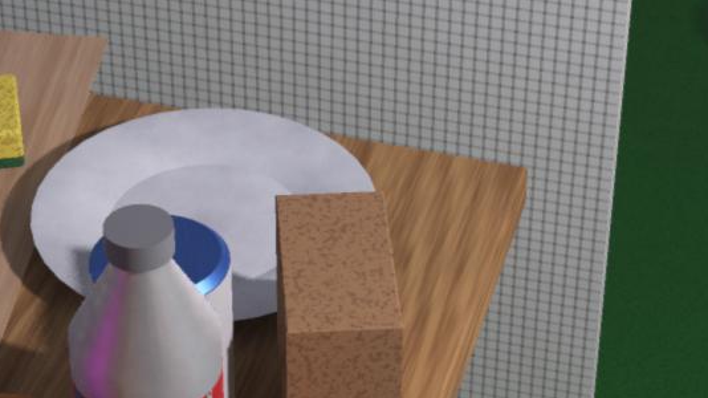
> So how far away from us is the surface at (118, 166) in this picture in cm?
130.7 cm
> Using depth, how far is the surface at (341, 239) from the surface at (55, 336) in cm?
18.1 cm
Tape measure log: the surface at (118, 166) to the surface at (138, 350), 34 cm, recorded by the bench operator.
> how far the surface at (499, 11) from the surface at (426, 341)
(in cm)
47.3 cm
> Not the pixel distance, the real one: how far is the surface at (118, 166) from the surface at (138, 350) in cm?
34 cm
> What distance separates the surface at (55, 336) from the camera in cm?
119.9 cm
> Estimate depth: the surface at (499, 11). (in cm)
162 cm
